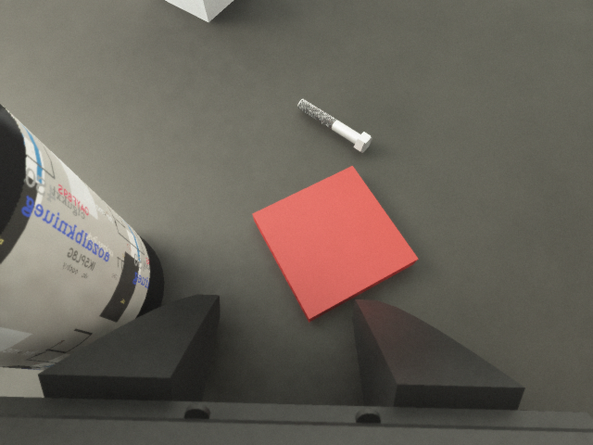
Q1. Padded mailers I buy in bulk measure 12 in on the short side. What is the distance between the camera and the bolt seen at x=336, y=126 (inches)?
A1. 6.5 in

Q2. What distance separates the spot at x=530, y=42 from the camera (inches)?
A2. 7.6 in

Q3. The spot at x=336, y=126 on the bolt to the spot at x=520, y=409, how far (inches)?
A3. 4.9 in

